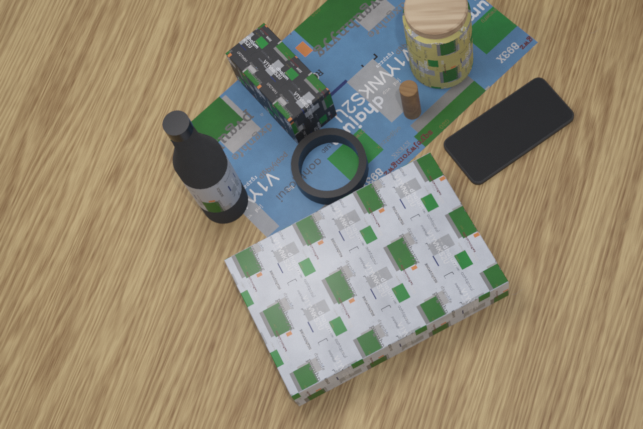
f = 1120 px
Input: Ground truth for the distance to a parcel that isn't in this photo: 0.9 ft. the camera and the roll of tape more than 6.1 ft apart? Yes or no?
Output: no
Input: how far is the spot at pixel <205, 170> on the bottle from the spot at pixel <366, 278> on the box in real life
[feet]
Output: approx. 0.7 ft
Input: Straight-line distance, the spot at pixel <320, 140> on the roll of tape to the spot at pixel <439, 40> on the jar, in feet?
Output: approx. 0.7 ft
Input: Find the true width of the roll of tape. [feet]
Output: approx. 0.3 ft
